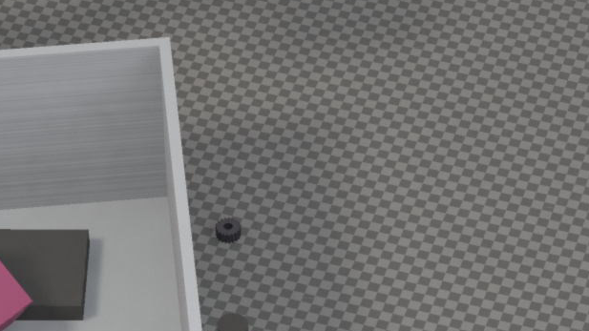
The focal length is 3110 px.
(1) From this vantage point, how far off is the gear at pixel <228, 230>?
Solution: 3.24 m
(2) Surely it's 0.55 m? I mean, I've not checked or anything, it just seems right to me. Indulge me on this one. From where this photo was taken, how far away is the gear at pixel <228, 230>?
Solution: 3.24 m
